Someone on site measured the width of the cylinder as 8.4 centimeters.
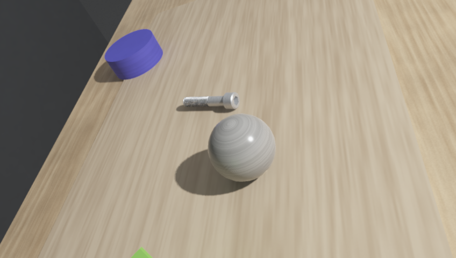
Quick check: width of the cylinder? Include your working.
Physical size ≈ 8.4 cm, as given
No estimate is needed, so the answer is 8.4 cm.
